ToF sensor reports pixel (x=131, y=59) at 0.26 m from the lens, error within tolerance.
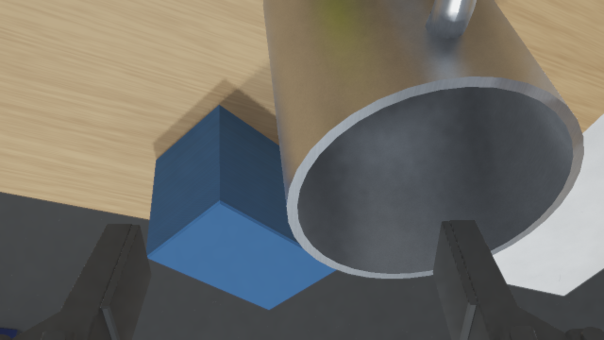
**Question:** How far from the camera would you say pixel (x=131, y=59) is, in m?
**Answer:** The distance between the lens and pixel (x=131, y=59) is 0.26 m.

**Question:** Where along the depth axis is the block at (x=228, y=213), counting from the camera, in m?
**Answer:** The block at (x=228, y=213) sits 0.245 m from the camera.

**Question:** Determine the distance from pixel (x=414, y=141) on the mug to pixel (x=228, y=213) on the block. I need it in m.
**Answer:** The direct distance between pixel (x=414, y=141) on the mug and pixel (x=228, y=213) on the block works out to 0.09 m.

